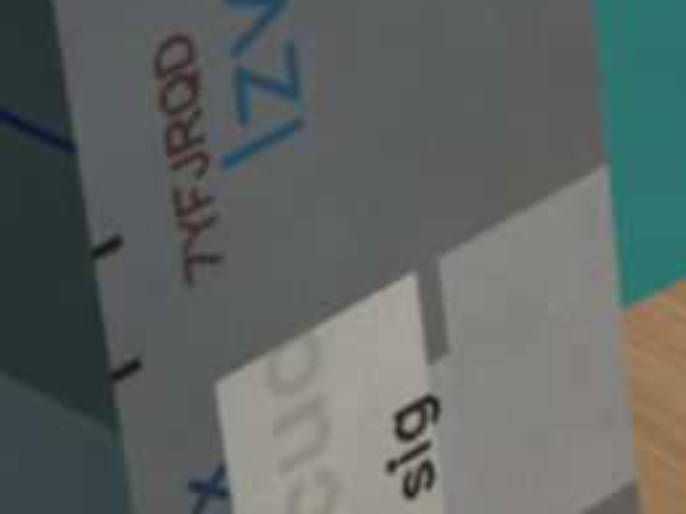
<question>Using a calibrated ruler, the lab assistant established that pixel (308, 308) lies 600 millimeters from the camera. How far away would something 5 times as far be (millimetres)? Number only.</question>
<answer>3000</answer>
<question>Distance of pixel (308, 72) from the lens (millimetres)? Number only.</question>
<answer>586</answer>
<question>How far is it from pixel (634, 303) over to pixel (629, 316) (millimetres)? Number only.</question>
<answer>6</answer>
